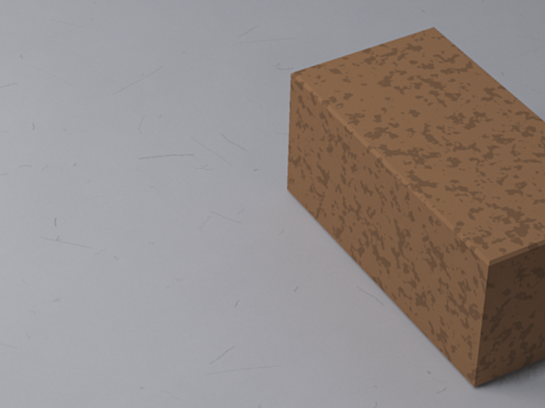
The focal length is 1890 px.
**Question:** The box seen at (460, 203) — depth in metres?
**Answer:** 0.484 m

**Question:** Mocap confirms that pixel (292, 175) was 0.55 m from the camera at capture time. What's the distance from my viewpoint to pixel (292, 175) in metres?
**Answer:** 0.55 m

